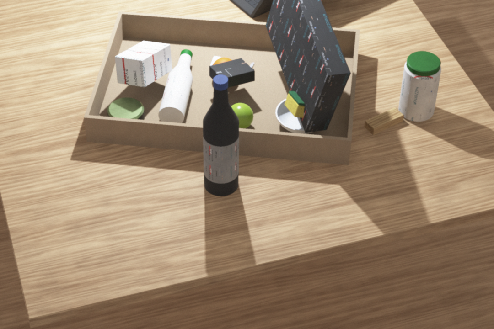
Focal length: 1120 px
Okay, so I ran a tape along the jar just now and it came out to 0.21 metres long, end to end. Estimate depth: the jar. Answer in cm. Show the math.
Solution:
True size ≈ 21.0 cm (as stated)
Edge pixels: (415, 121), (425, 51)
Size in the image = sqrt((425 - 415)^2 + (121 - 51)^2) = 71 px
Distance from the camera = focal length * true size / size in the image = 1120 * 21.0 / 71 = 331.3 cm
